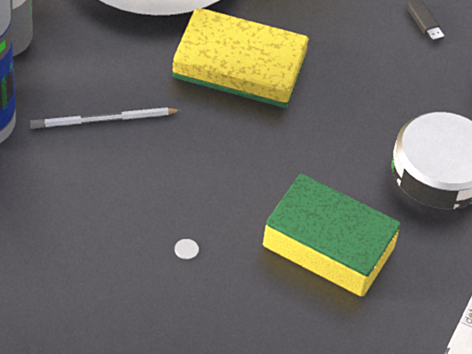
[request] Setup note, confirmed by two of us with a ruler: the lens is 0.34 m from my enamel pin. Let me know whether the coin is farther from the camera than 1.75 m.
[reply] no
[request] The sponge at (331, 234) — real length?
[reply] about 0.1 m
